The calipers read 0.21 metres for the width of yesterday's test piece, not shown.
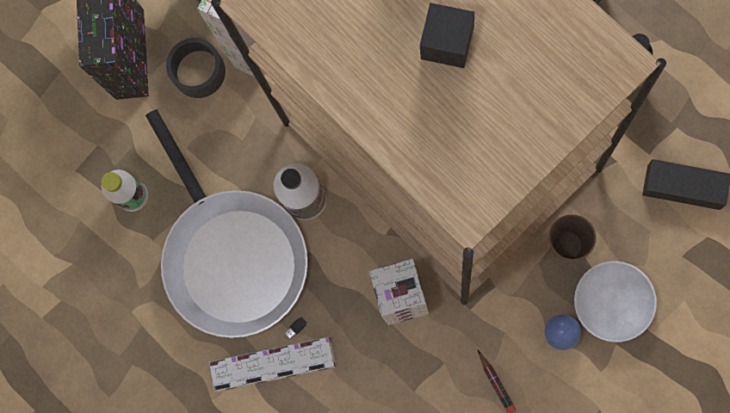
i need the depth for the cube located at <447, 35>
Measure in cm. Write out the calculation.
Physical size ≈ 5.3 cm
Endpoints: (423, 30), (470, 40)
Size in pixels = sqrt((470 - 423)^2 + (40 - 30)^2) = 48 px
Focal length ≈ 1160 px
Distance = focal length * physical size / size in pixels = 1160 * 5.3 / 48 = 128.1 cm
